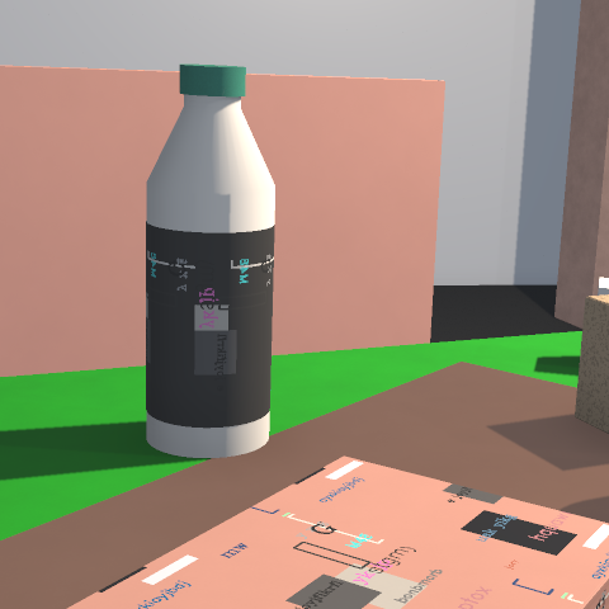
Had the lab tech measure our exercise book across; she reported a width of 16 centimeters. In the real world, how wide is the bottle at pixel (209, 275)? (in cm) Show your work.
Depth ≈ 52.2 cm
Endpoints: (146, 261), (273, 261)
Size in pixels = 273 − 146 = 127 px
Focal length ≈ 1130 px
Real size = depth × size in pixels / focal length = 52.2 × 127 / 1130 = 5.9 cm
